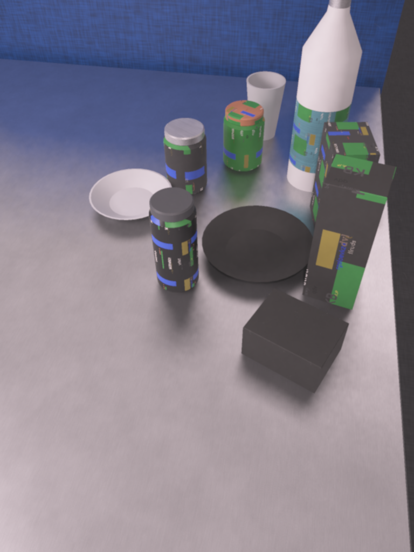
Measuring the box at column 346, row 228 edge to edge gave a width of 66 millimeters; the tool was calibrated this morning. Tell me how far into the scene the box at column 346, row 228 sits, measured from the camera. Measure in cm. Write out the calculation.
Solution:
True span = 6.6 cm, as given
Endpoints: (316, 221), (374, 238)
Span in the image = √((374 - 316)² + (238 - 221)²) = 60 px
Focal length ≈ 500 px
Distance = focal length × true span / span in the image = 500 × 6.6 / 60 = 55.0 cm
